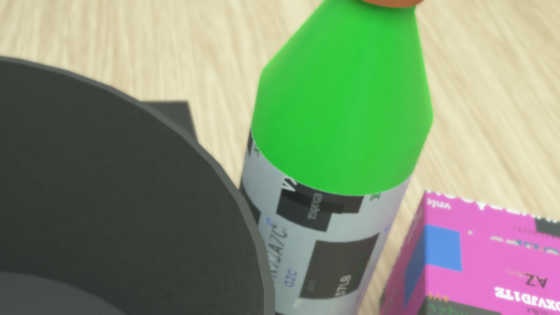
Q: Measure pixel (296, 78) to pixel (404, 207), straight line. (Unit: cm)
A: 19.4
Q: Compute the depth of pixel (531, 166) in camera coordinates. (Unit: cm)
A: 44.6
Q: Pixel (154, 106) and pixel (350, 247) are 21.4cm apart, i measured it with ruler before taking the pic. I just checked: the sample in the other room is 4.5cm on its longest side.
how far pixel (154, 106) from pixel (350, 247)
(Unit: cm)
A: 21.4
